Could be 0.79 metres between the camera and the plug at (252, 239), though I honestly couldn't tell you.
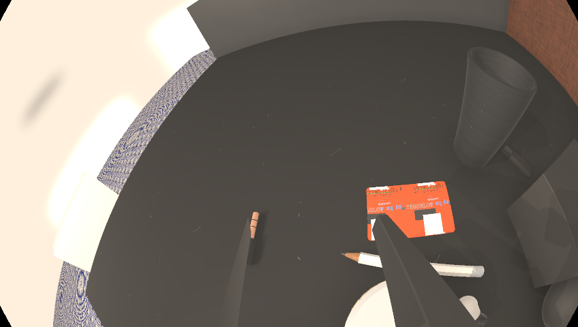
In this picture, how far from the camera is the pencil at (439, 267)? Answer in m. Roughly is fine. 0.11 metres or so.
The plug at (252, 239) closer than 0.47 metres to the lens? Yes.
